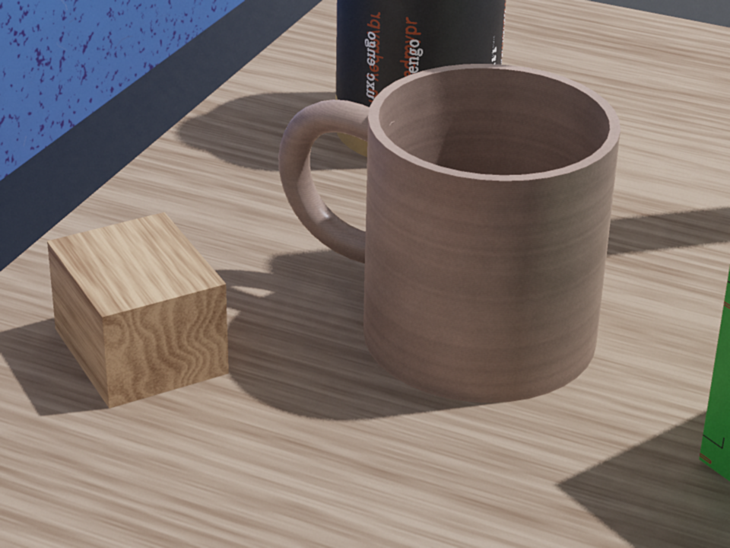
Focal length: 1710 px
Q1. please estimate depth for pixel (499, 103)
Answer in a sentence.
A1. The camera is separated from pixel (499, 103) by 0.536 m.

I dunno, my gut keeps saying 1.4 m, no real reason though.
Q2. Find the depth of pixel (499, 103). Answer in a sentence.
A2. The camera is separated from pixel (499, 103) by 0.536 m.

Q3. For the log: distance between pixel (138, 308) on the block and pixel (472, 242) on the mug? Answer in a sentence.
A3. The distance from pixel (138, 308) on the block to pixel (472, 242) on the mug is 0.098 m.

